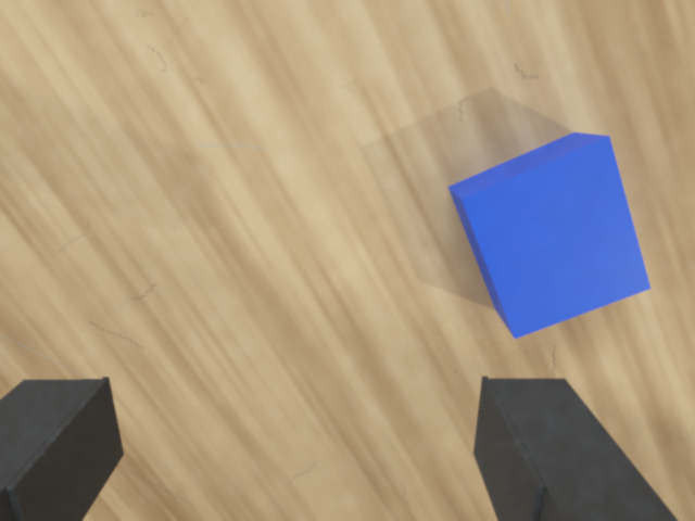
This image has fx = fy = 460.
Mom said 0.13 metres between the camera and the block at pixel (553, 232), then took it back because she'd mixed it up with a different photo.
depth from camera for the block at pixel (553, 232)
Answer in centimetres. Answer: 11.6 cm
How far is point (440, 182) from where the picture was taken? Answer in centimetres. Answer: 13.1 cm
